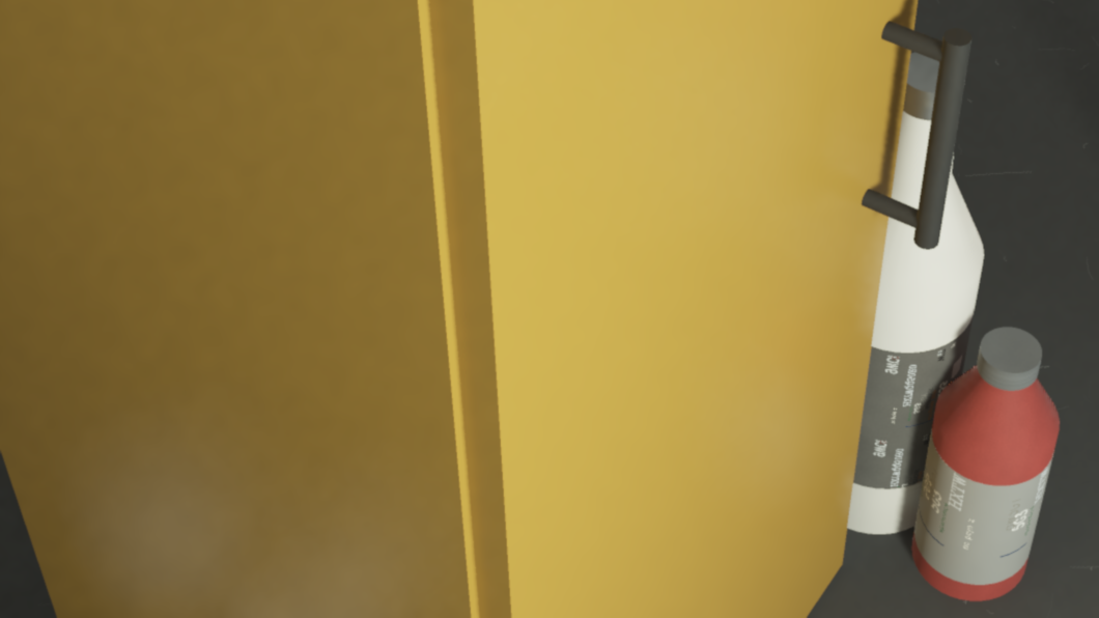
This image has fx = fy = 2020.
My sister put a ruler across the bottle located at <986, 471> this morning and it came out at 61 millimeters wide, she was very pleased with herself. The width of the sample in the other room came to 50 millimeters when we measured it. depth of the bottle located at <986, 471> 1003 millimeters
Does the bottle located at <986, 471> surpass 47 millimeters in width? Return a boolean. True
